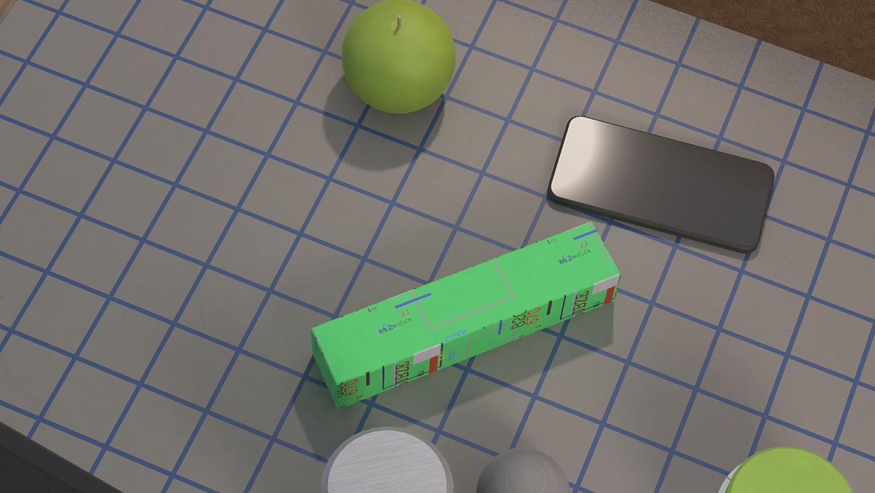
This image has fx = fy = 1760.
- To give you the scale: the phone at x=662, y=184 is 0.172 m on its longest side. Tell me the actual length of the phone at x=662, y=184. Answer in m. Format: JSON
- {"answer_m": 0.172}
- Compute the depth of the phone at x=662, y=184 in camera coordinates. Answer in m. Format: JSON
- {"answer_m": 1.409}
